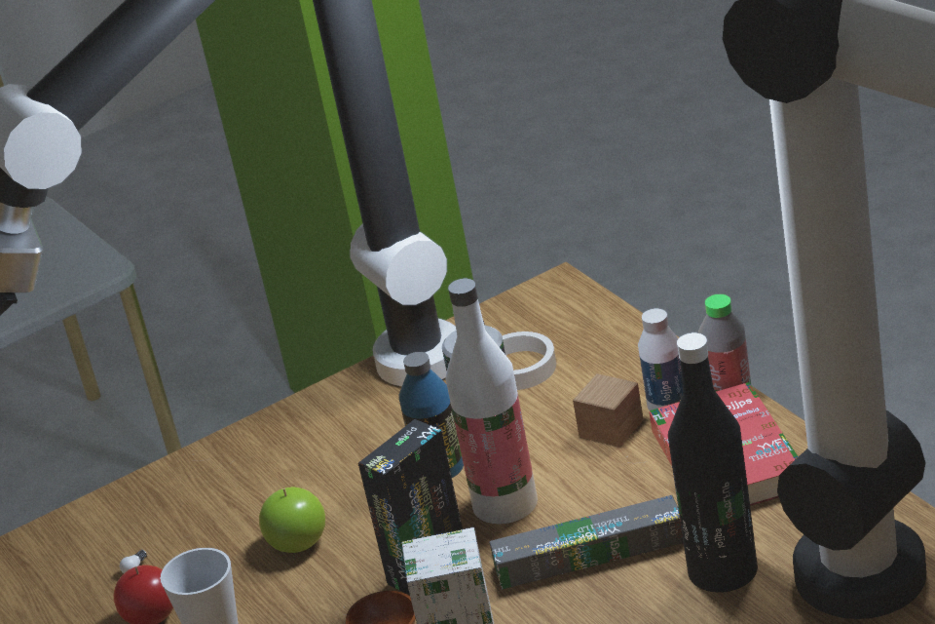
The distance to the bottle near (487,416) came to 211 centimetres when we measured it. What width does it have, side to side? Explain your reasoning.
Distance from the camera = 211.0 cm (as stated)
Endpoints: (452, 407), (517, 394)
Size in pixels = sqrt((517 - 452)^2 + (407 - 394)^2) = 66 px
Focal length: about 2230 px
Real size = distance from the camera * size in pixels / focal length = 211.0 * 66 / 2230 = 6.2 cm
